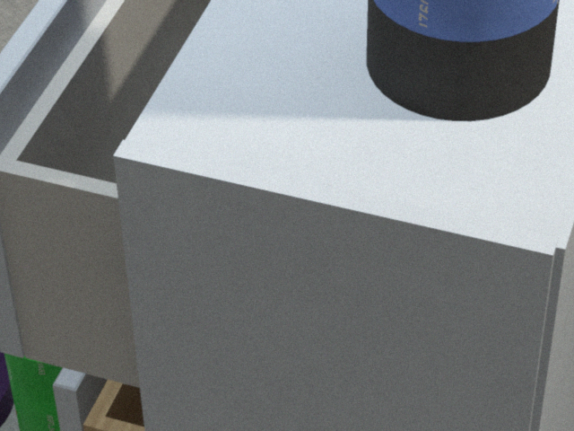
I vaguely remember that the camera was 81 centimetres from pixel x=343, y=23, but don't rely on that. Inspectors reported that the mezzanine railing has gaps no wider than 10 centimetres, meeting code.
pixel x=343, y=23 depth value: 71 centimetres.
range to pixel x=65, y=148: 76 centimetres.
